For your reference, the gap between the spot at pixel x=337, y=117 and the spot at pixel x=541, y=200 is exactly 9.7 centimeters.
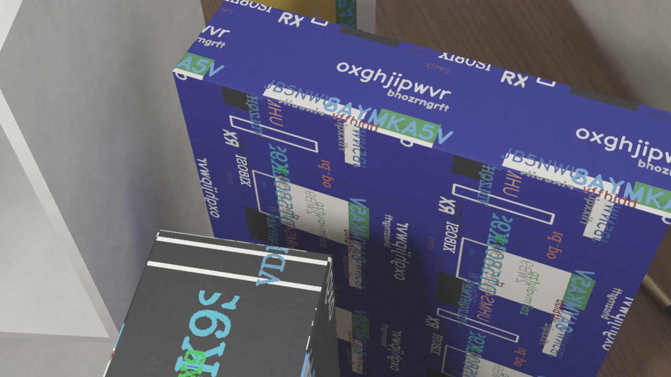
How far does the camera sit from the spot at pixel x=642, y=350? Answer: 64.8 centimeters
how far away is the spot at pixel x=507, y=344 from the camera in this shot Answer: 48.3 centimeters
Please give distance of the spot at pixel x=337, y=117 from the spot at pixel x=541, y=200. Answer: 9.7 centimeters
